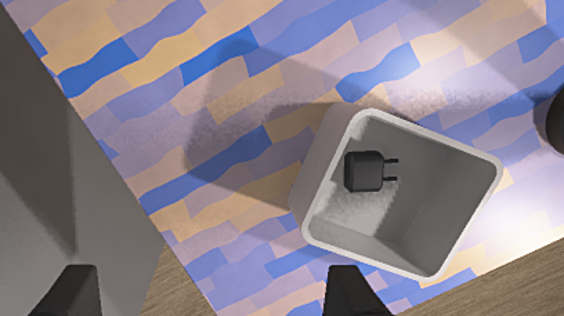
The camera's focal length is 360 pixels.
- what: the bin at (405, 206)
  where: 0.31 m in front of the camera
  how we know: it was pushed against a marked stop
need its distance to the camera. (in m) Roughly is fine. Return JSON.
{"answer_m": 0.31}
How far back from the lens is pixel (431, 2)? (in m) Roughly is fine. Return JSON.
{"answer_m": 0.28}
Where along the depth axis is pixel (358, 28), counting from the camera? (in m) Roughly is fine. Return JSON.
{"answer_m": 0.27}
